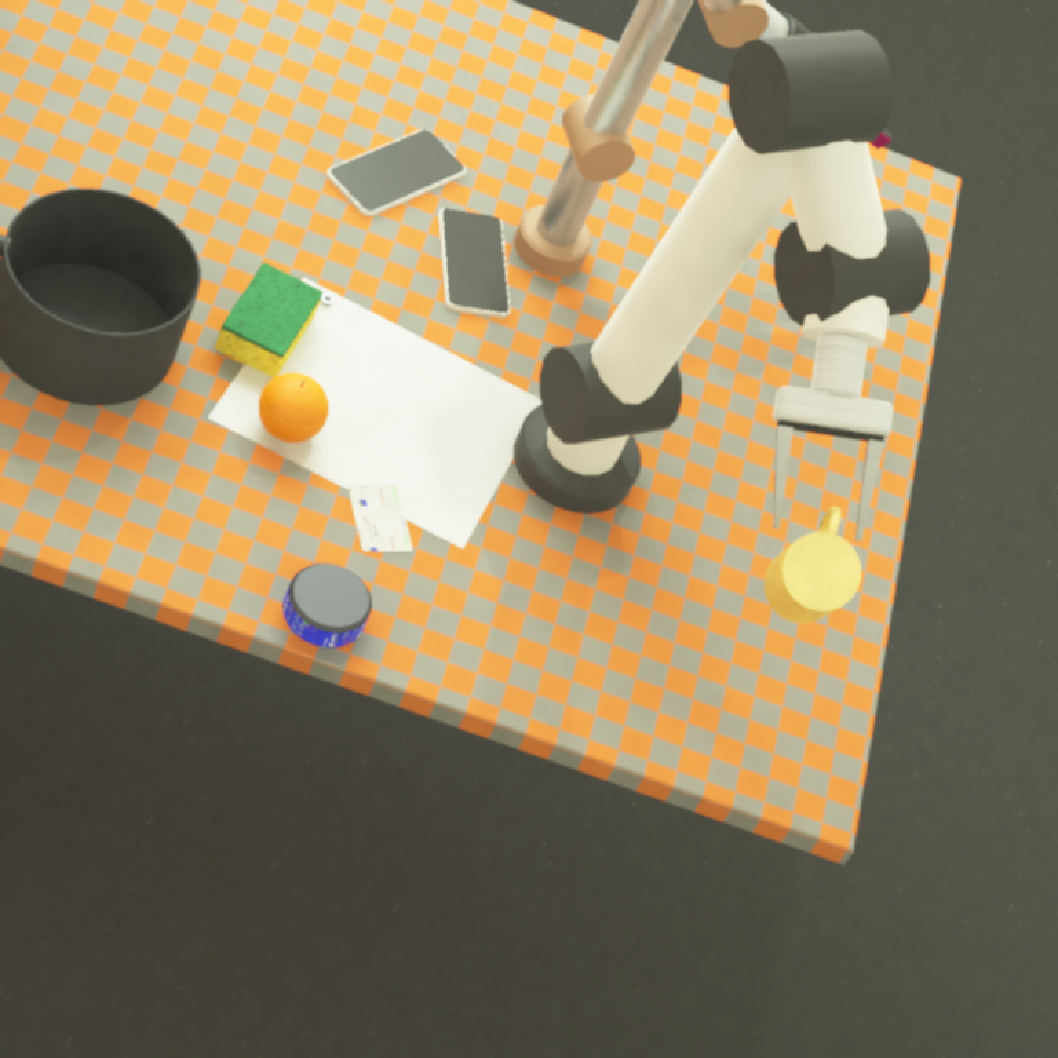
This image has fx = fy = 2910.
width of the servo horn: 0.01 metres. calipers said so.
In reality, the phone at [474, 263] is 0.07 metres wide.
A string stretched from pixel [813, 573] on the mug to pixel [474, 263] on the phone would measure 0.76 metres.
